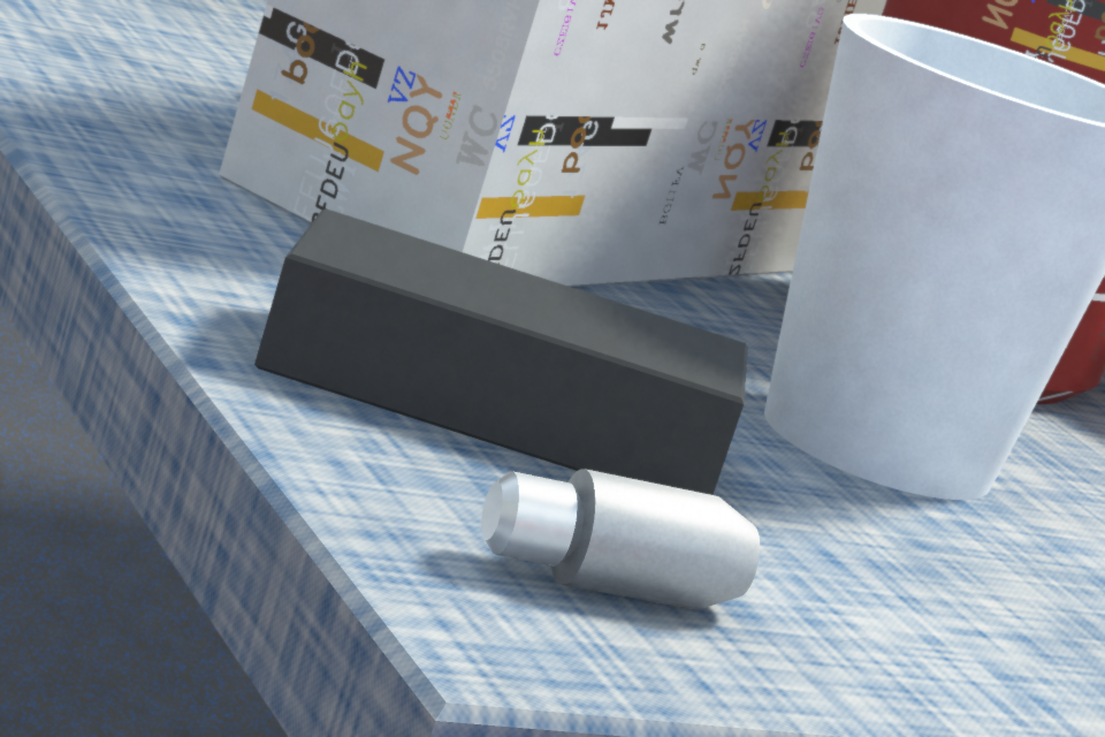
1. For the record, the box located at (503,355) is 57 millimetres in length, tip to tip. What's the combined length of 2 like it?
114 millimetres.
